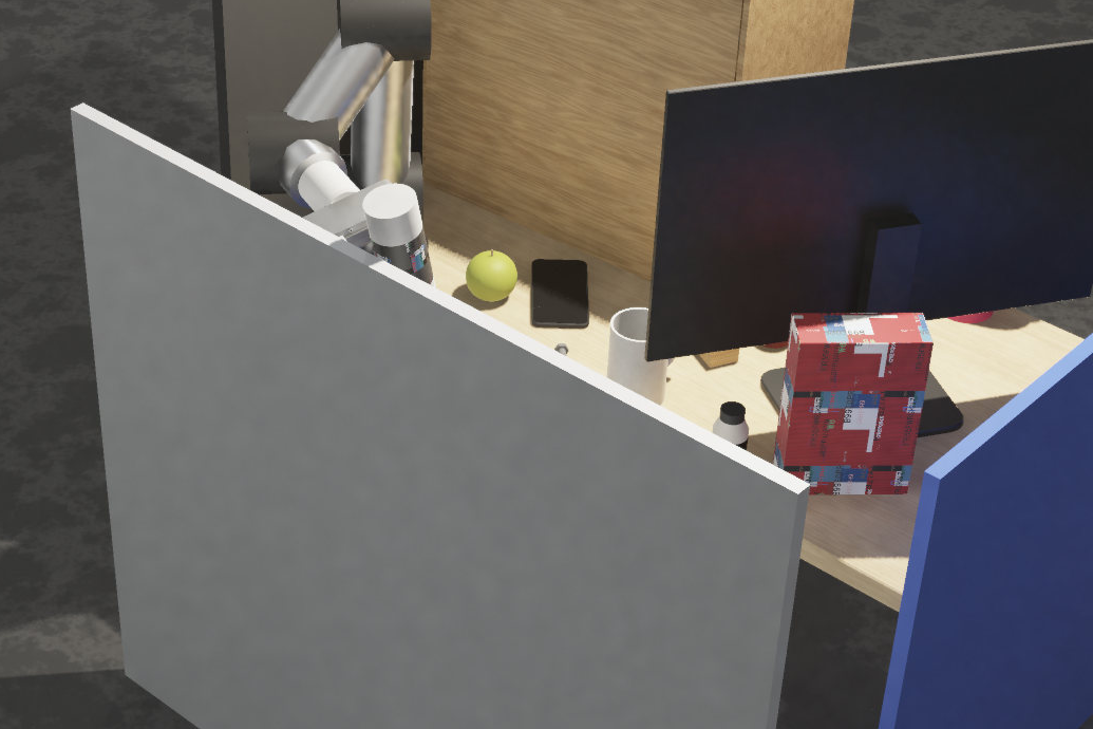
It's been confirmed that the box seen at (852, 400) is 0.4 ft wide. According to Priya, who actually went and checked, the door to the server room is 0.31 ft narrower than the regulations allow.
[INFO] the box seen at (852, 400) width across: 0.4 ft
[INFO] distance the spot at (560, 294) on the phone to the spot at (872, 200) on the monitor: 1.3 ft
